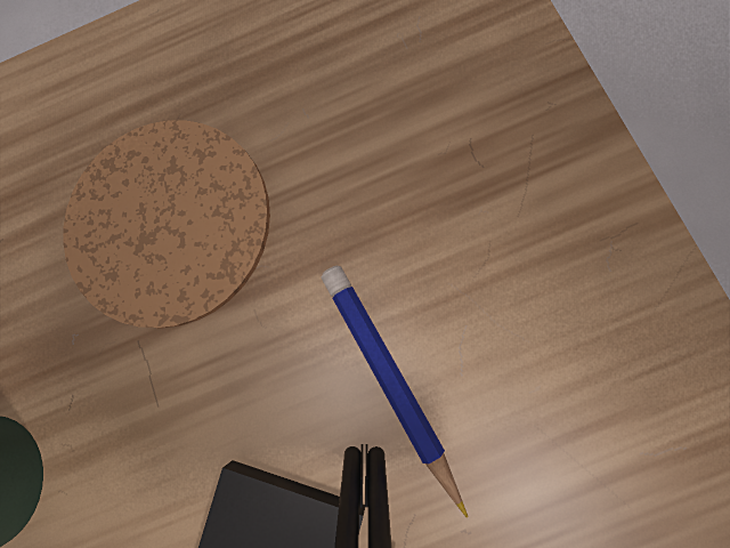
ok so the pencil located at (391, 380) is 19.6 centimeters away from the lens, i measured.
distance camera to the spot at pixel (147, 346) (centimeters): 22.5
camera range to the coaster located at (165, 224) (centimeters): 23
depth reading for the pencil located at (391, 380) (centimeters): 19.6
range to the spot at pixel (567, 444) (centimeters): 19.5
